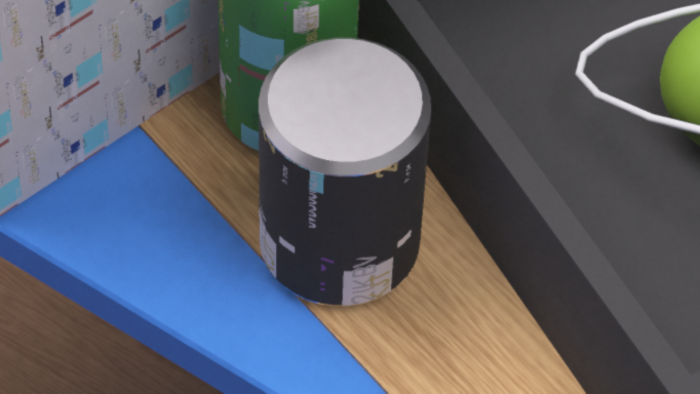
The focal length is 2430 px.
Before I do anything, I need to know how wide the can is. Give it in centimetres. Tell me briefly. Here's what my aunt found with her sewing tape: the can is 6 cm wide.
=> It's 6 cm, as stated.
